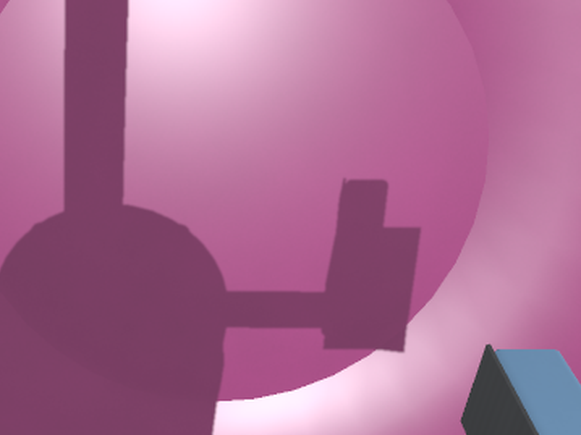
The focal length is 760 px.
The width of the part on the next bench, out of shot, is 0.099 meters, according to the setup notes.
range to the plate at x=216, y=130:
0.195 meters
